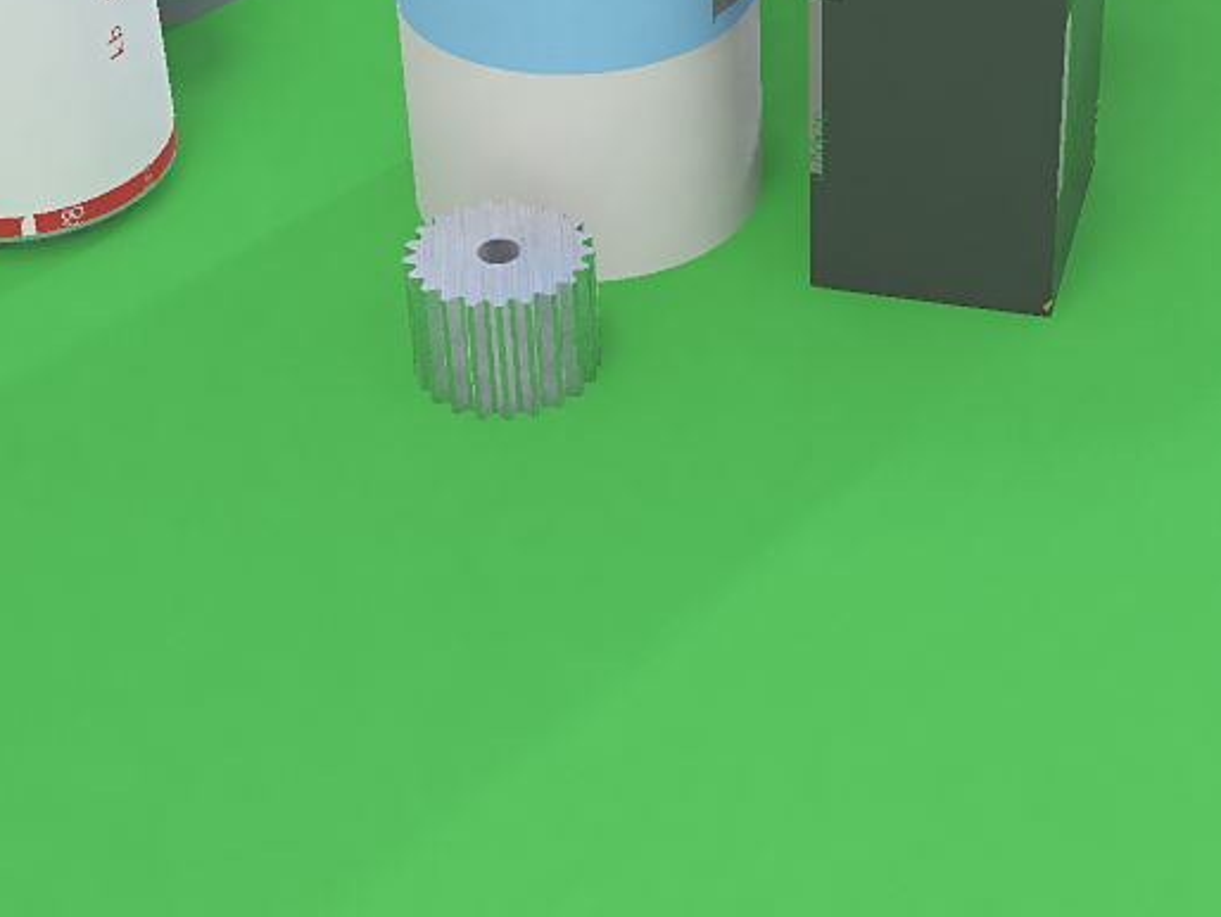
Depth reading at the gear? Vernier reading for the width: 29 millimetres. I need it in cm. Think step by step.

True size = 2.9 cm, as given
Endpoints: (409, 315), (596, 304)
Apparent size = √((596 - 409)² + (315 - 304)²) = 187 px
Focal length ≈ 2990 px
Depth = focal length · true size / apparent size = 2990 · 2.9 / 187 = 46.4 cm
